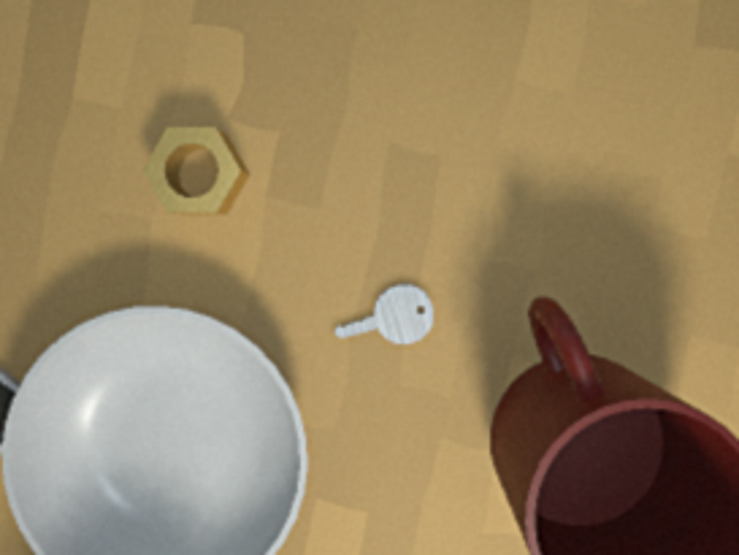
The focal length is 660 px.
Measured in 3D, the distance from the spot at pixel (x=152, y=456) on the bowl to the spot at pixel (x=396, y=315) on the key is 0.135 metres.
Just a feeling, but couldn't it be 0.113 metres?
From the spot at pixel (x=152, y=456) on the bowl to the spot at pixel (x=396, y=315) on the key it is 0.135 metres.
